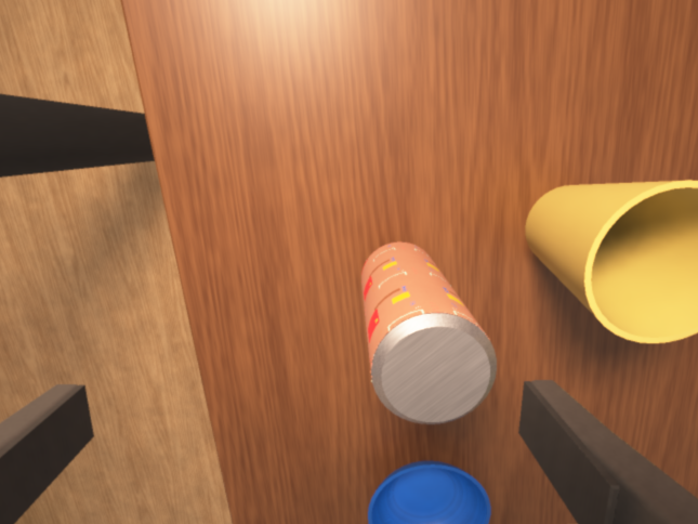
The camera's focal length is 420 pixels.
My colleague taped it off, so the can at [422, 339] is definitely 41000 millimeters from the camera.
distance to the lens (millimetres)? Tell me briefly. It looks closer to 170 millimeters, so I'd double-check that 41000 millimeters.
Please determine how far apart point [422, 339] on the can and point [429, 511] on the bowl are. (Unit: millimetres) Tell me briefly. Looks like 263 millimeters.
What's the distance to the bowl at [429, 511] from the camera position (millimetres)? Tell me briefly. The depth is 357 millimeters.
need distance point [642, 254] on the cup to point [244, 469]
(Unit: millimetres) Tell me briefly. ~332 millimeters
